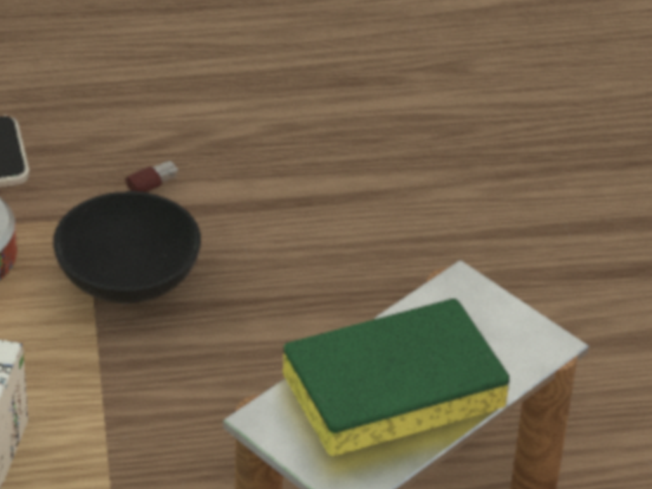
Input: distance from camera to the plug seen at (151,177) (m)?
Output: 1.57
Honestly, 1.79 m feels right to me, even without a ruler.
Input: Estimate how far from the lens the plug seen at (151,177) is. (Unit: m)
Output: 1.57
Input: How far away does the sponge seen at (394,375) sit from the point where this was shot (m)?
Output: 1.23
